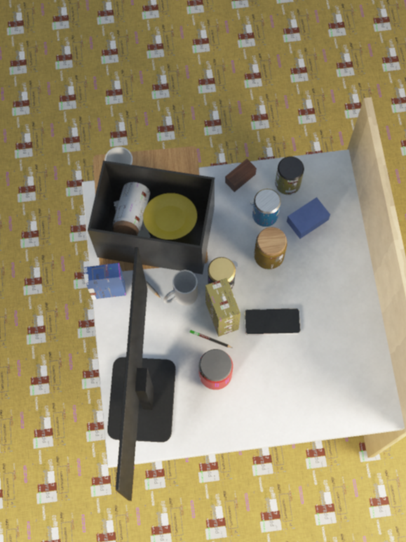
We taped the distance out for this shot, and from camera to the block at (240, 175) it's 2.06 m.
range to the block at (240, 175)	2.06 m
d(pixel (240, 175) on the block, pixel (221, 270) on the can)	0.25 m
